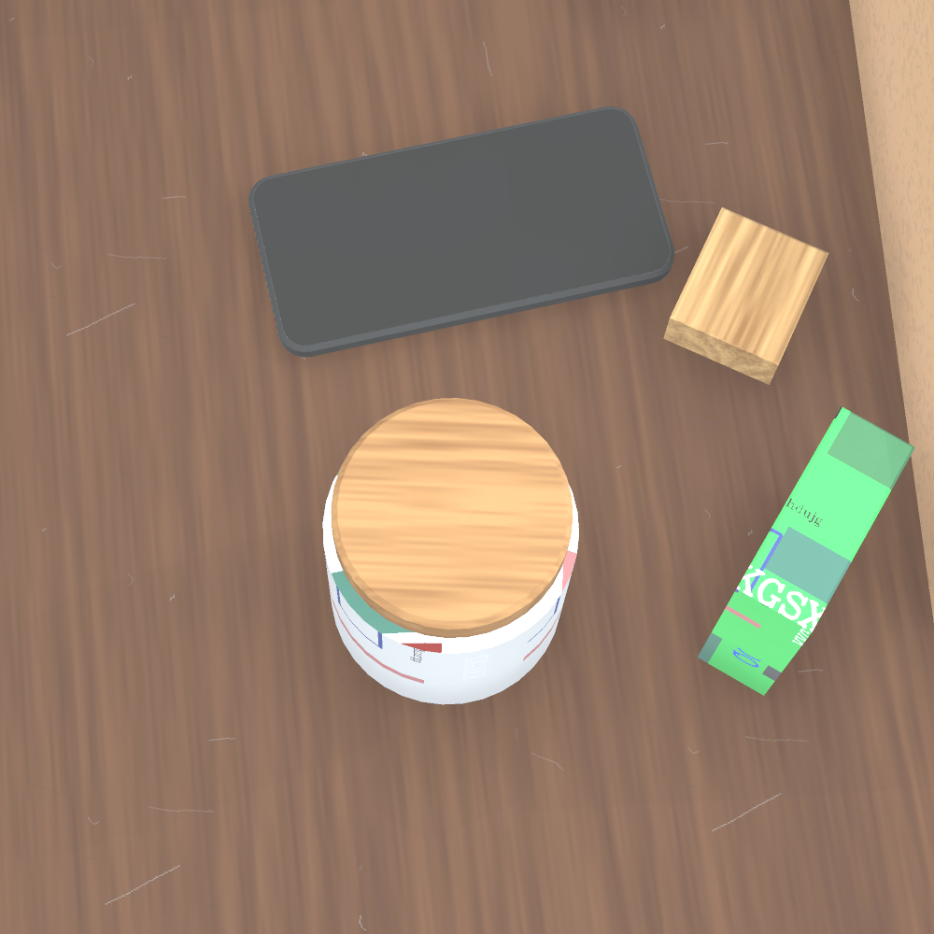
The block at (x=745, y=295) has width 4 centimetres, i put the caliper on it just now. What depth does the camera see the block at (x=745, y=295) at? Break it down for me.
True size ≈ 4.0 cm, as given
Edges: (692, 271), (798, 319)
Size in pixels = √((798 − 692)² + (319 − 271)²) = 116 px
Focal length ≈ 2090 px
Depth = focal length × true size ÷ size in pixels = 2090 × 4.0 ÷ 116 = 72.1 cm
